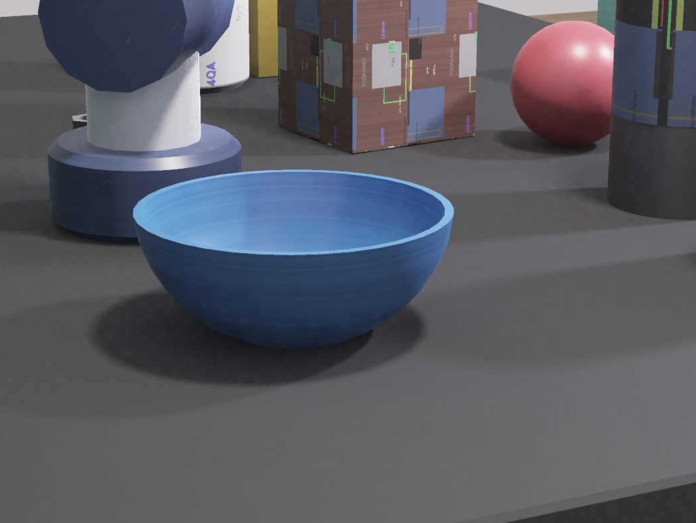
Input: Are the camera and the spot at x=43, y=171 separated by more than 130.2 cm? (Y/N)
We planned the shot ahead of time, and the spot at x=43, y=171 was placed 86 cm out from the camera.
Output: N
